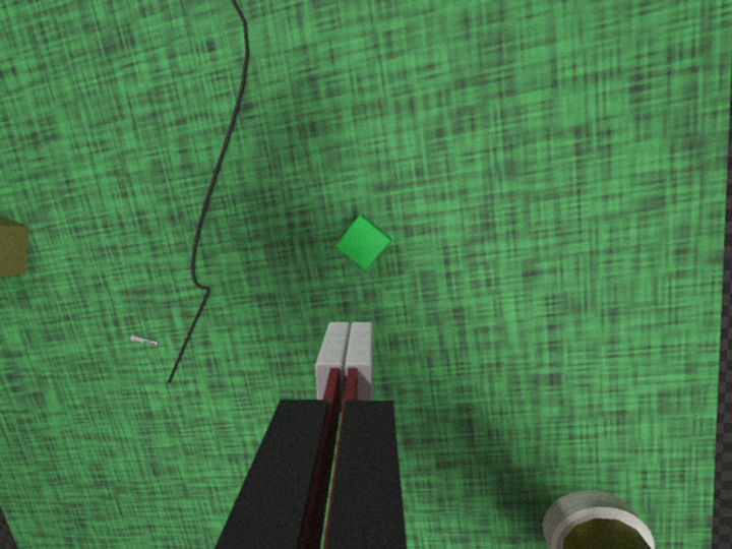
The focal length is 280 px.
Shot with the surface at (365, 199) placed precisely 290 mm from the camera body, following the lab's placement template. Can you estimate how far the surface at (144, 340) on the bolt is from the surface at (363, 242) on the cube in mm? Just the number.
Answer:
299
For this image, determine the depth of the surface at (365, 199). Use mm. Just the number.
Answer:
290
